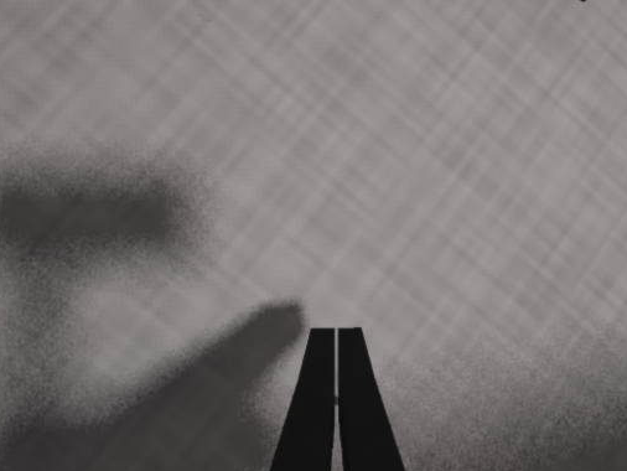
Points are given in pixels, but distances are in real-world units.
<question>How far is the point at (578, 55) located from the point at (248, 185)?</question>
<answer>15.5 centimetres.</answer>
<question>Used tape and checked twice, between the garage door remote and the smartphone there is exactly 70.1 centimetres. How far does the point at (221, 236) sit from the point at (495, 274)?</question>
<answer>11.1 centimetres.</answer>
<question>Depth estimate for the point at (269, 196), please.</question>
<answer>19.1 centimetres.</answer>
